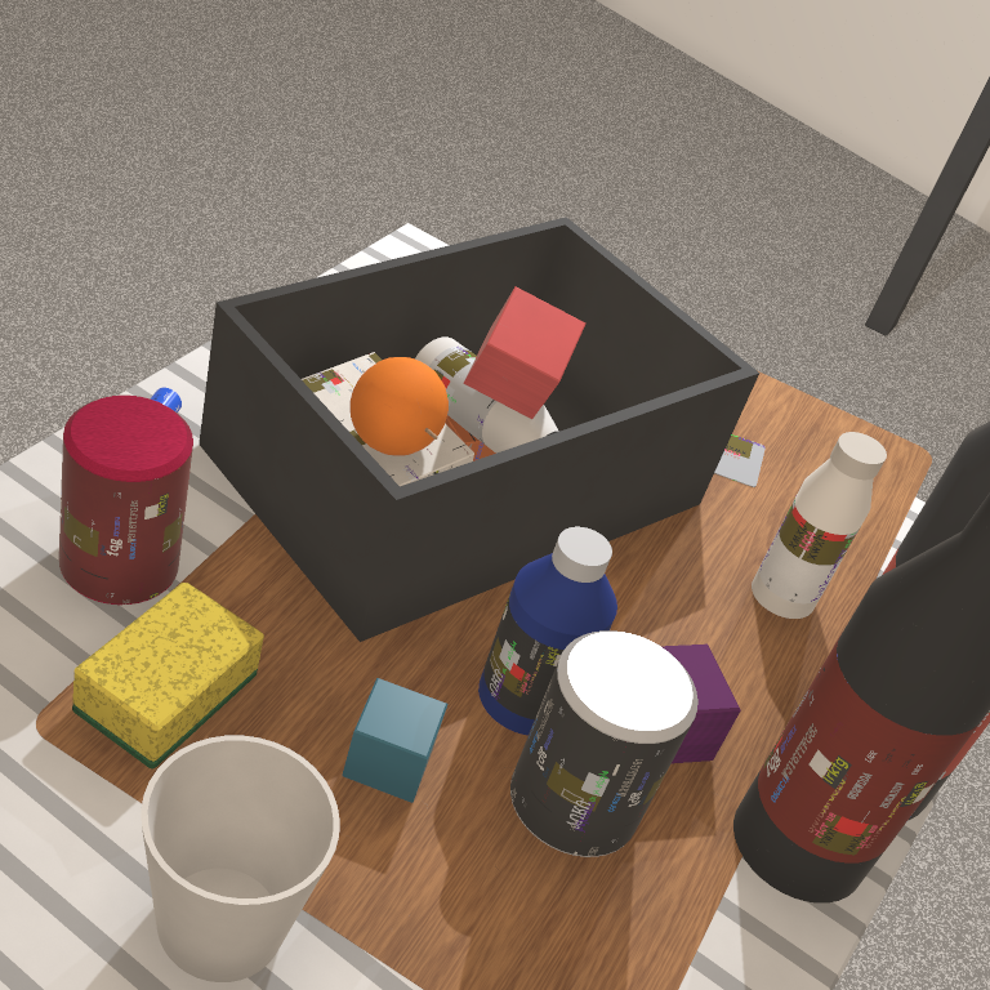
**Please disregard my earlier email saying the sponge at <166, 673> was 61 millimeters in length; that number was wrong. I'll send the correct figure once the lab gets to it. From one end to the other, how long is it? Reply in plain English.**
I make the sponge at <166, 673> about 100 millimeters.

